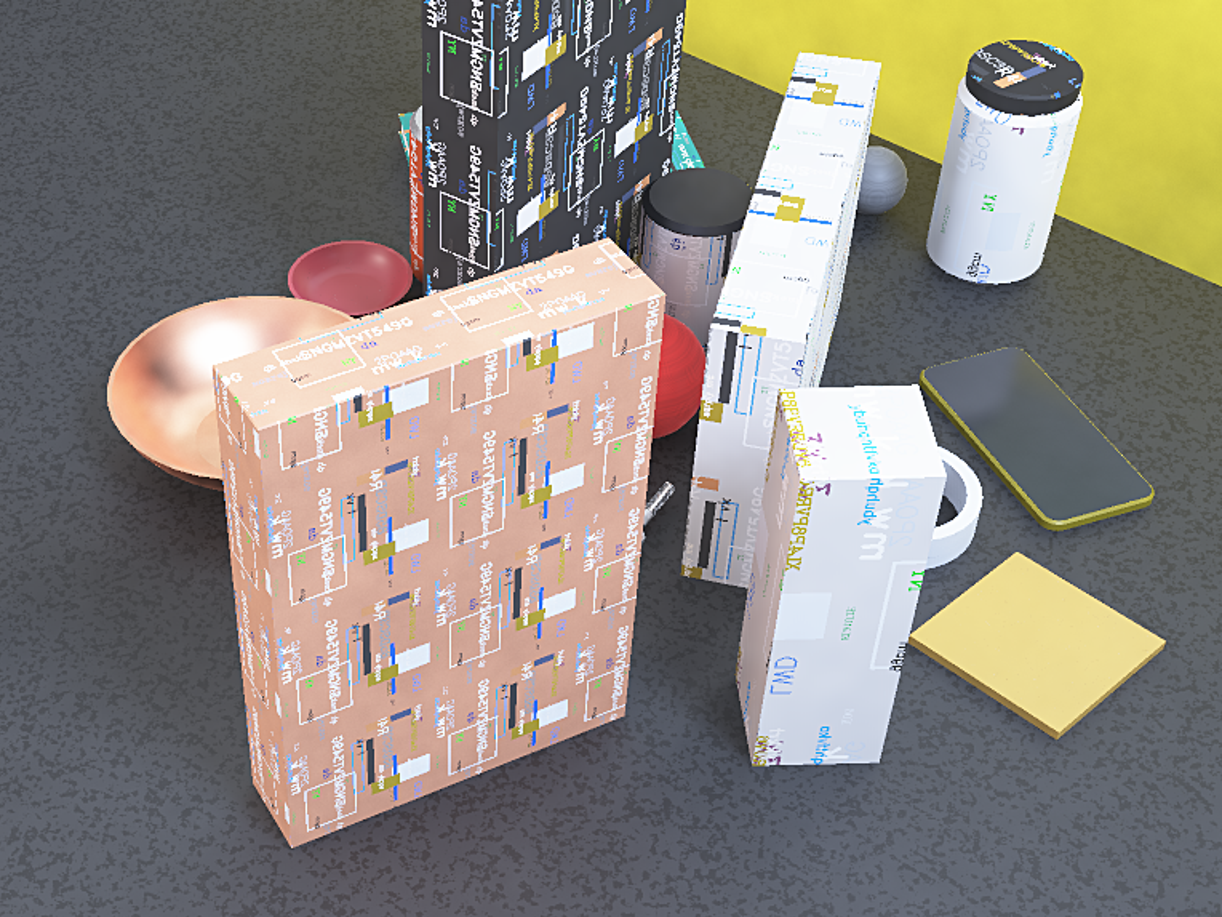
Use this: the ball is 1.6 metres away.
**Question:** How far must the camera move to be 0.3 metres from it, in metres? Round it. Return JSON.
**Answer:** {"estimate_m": 1.3}

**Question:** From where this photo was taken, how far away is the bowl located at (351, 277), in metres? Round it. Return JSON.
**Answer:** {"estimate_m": 1.6}

